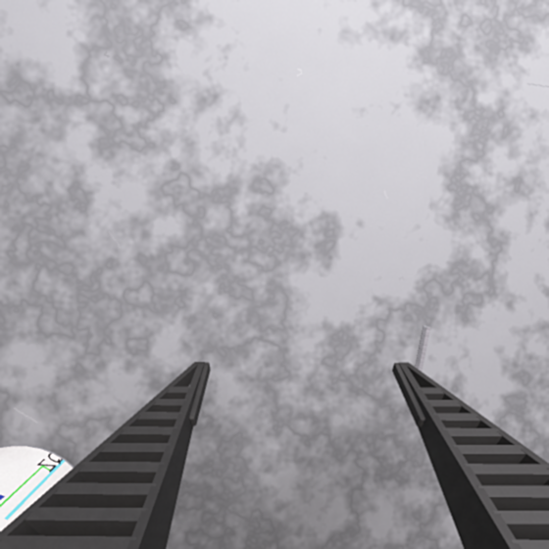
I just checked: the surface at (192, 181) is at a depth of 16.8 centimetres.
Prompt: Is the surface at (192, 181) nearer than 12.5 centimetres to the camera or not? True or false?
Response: False

